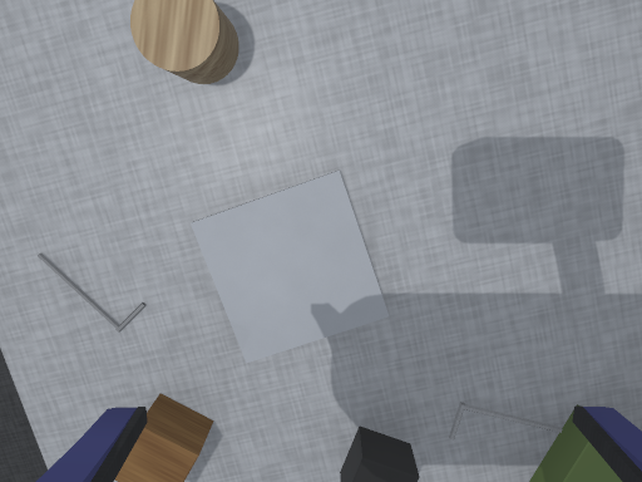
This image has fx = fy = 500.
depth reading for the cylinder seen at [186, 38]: 245mm
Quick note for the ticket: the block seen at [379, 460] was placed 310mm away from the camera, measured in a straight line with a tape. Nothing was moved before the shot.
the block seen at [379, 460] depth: 310mm
